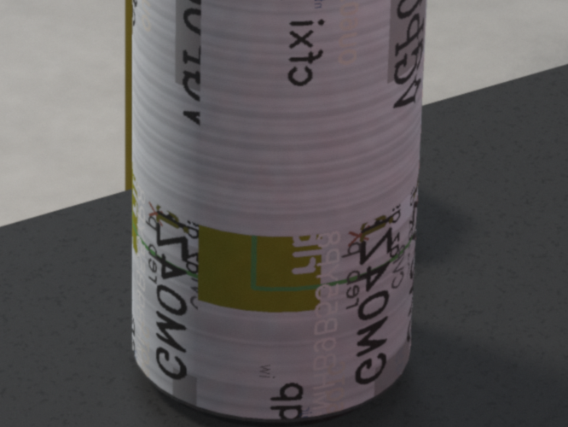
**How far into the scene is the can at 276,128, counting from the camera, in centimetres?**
73.6

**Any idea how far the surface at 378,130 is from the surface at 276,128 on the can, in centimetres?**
2.5

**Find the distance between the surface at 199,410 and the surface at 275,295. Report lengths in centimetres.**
3.8

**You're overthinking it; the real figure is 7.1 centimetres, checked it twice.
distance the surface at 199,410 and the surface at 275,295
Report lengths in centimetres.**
7.1

